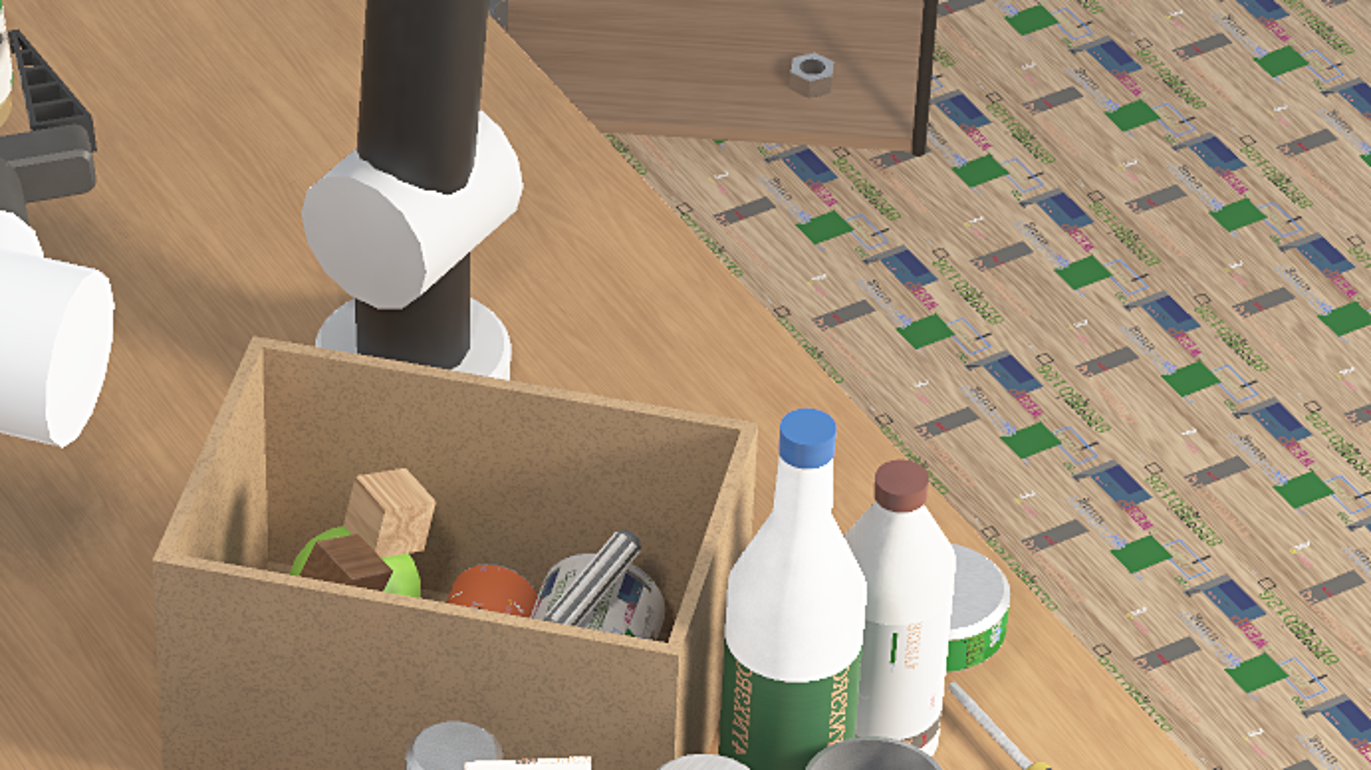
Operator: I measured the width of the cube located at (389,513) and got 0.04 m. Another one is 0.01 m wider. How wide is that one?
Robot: 0.05 m
